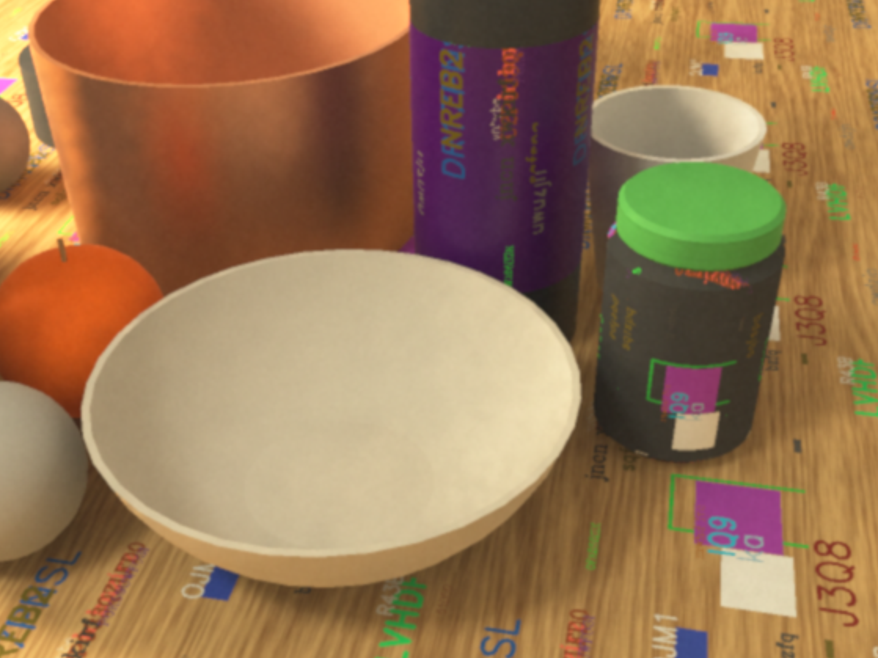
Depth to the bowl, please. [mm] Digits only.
499
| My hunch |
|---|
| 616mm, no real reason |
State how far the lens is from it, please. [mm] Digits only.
499
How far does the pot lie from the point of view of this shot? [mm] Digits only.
528
